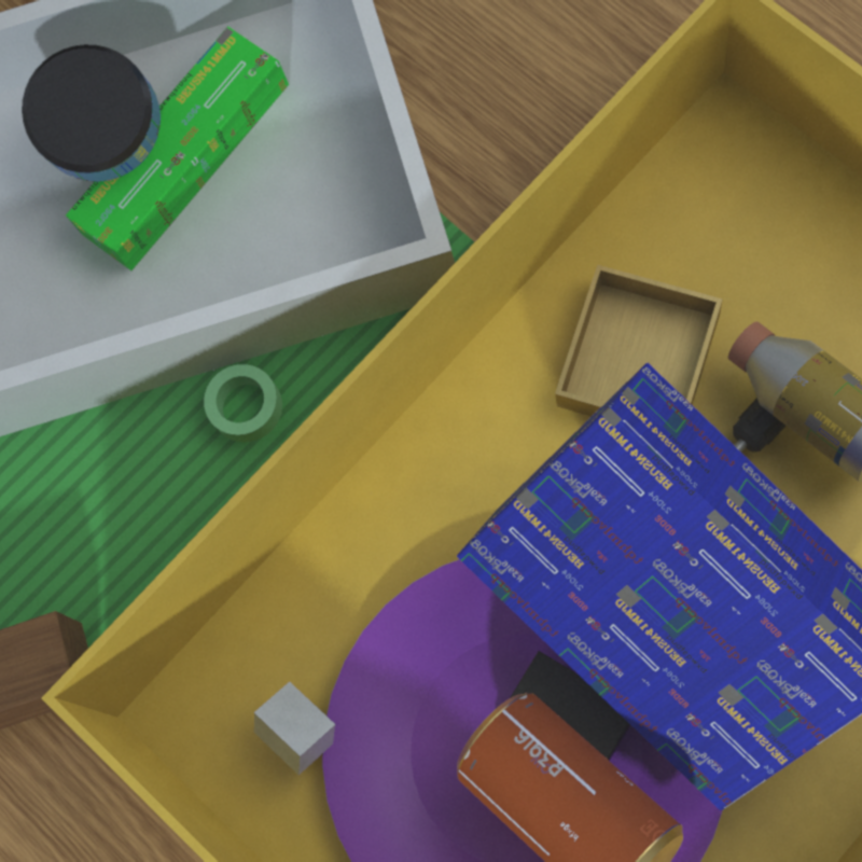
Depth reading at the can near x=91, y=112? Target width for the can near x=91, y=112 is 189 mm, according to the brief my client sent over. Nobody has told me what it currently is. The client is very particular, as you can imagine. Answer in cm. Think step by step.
True span: about 8.9 cm
Edge pixels: (42, 63), (140, 162)
Apparent span = sqrt((140 - 42)^2 + (162 - 63)^2) = 139 px
Focal length: about 1620 px
Depth = focal length * true span / apparent span = 1620 * 8.9 / 139 = 103.7 cm
